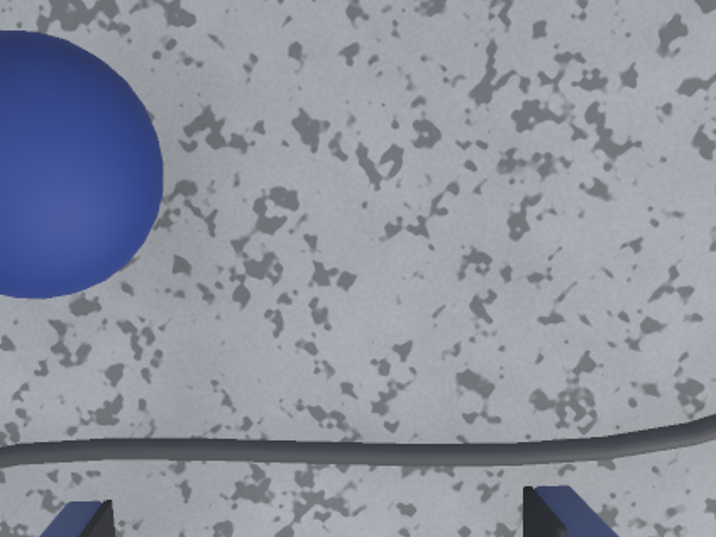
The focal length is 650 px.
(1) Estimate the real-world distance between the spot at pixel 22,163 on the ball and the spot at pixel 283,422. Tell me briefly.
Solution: Around 7.2 centimetres.
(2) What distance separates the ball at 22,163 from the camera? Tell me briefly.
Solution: Close to 8.5 centimetres.
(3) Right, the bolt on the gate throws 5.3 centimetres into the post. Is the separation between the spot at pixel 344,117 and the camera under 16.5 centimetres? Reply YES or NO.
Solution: YES.
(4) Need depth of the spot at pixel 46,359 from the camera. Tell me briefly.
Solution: Approximately 12.9 centimetres.
